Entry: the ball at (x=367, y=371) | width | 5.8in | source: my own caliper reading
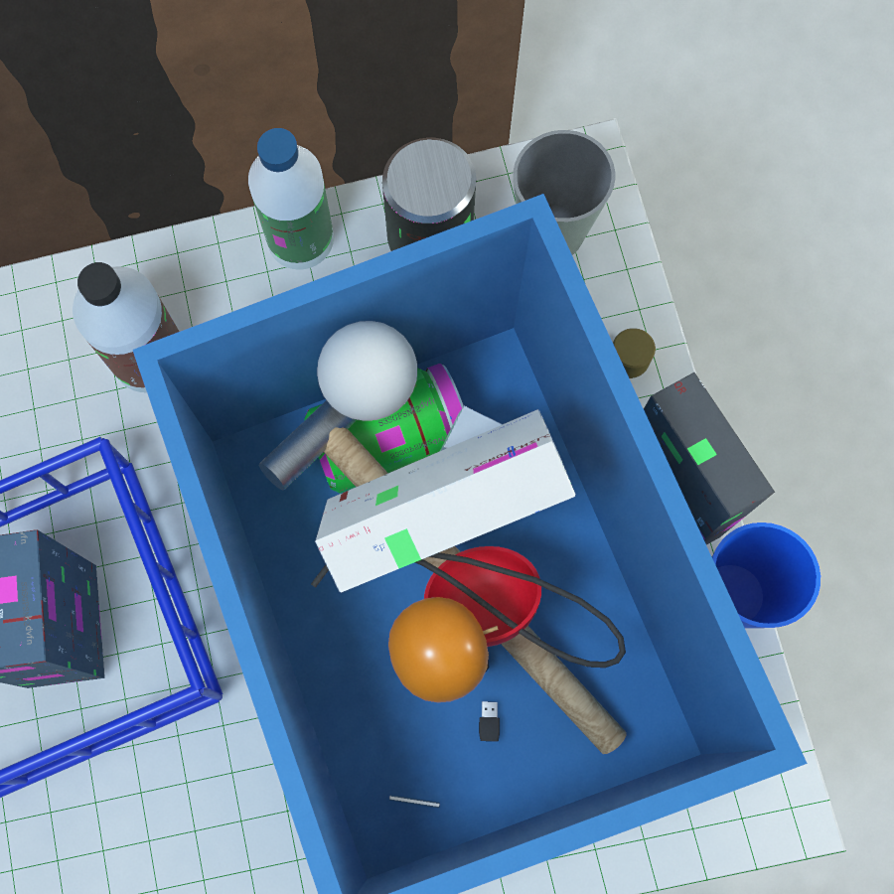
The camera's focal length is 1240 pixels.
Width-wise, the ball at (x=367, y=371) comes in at 5.8in.
